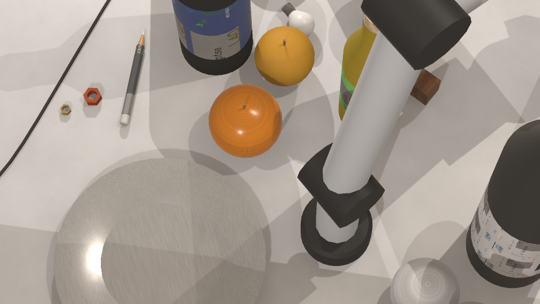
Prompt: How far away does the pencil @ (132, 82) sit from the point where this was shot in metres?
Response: Its depth is about 1.369 metres.

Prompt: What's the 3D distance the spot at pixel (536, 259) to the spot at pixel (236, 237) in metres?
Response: Estimated: 0.297 metres.

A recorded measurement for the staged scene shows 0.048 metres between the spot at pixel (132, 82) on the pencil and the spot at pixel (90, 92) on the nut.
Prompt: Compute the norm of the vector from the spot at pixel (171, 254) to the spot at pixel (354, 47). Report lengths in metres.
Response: It comes to 0.303 metres.

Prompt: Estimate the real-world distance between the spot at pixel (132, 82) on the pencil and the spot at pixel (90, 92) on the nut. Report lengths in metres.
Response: It comes to 0.048 metres.

